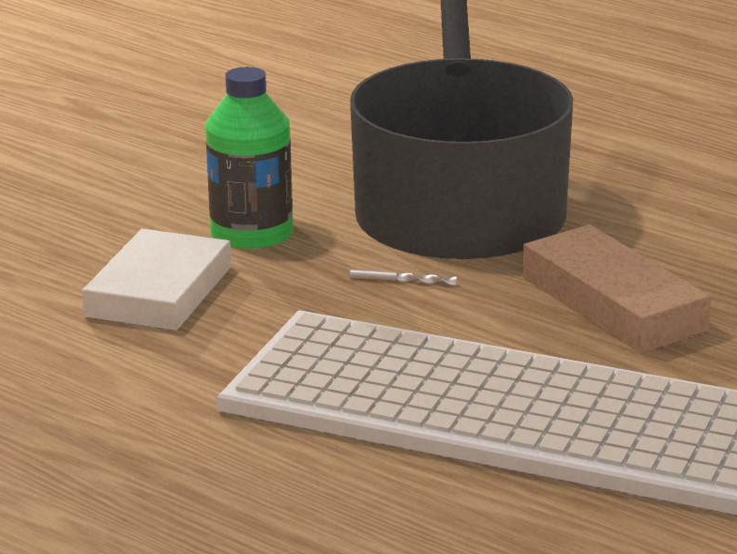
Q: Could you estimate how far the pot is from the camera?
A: Approximately 163 cm.
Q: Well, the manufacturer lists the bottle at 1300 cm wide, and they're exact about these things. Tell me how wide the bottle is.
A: It looks closer to 6 cm, so I'd double-check that 1300 cm.
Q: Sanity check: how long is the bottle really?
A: Approximately 14 cm.
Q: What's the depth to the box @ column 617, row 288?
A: Approximately 155 cm.
